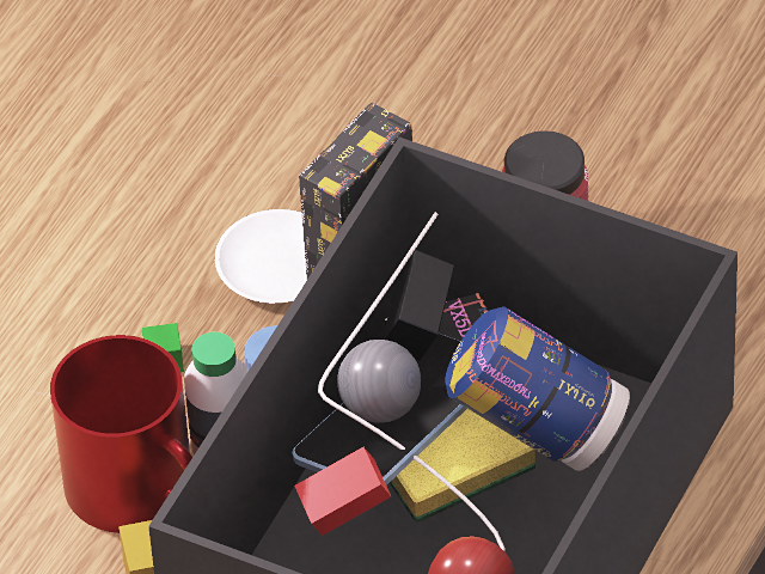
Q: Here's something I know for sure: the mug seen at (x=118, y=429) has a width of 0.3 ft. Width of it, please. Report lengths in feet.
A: 0.3
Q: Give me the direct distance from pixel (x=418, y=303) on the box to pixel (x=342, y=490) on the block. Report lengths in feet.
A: 0.6
